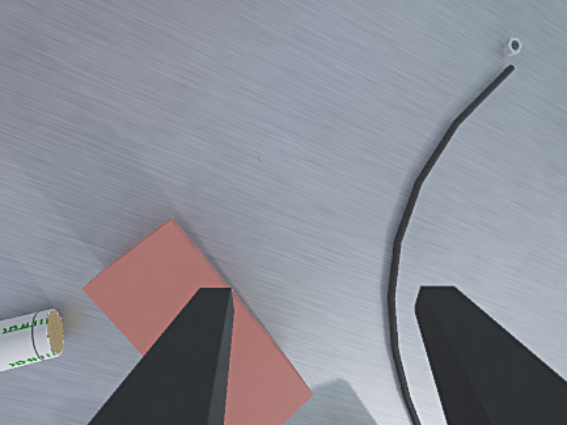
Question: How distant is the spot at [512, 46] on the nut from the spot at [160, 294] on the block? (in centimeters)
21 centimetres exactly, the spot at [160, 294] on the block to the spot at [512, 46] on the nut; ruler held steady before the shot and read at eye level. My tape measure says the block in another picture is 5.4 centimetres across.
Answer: 21 centimetres

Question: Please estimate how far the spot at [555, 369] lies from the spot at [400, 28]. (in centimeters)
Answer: 20 centimetres

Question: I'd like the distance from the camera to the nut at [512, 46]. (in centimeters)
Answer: 19.8 centimetres

